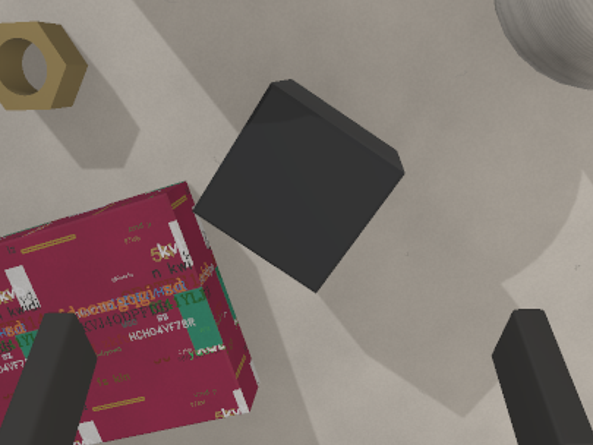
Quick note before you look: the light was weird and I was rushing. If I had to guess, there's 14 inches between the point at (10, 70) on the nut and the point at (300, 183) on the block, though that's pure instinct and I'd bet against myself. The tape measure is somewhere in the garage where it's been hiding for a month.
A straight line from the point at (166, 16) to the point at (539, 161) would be 4.8 inches long.
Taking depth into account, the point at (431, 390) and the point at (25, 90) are 6.7 inches apart.
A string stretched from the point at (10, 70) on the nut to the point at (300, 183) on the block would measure 4.2 inches.
